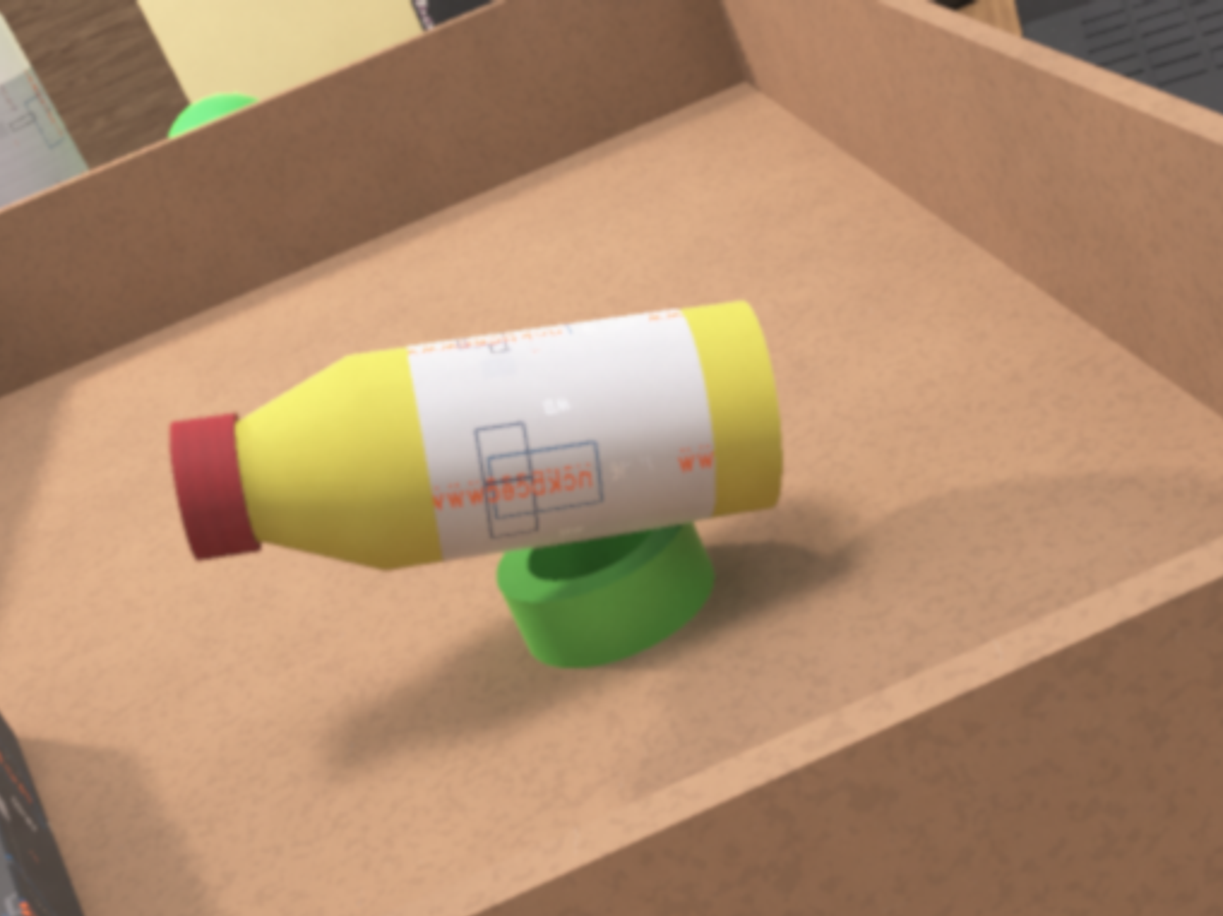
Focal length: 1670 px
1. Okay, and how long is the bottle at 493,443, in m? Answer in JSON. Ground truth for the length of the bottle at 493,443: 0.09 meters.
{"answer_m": 0.09}
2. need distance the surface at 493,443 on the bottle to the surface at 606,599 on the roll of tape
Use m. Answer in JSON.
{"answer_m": 0.03}
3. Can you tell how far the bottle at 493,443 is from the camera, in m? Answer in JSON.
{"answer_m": 0.25}
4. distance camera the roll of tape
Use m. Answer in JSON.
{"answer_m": 0.27}
